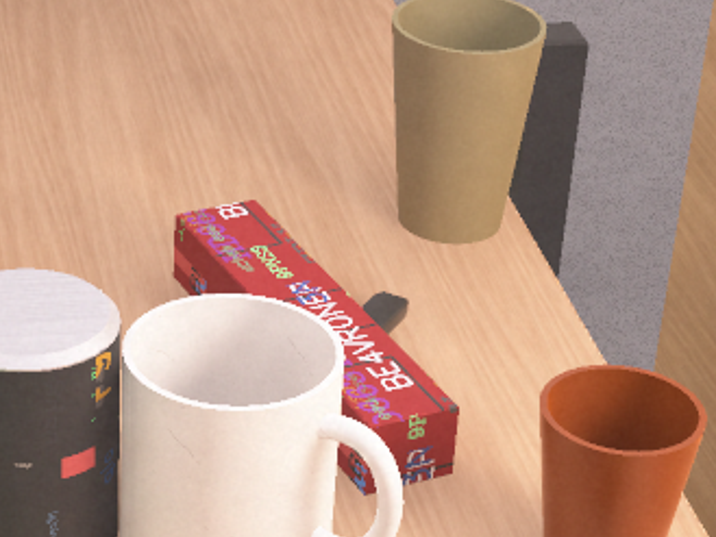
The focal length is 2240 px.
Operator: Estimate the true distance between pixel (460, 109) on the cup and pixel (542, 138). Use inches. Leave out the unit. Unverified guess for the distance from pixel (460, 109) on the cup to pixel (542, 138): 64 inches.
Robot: 56.6
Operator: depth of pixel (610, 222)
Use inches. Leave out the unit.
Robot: 112
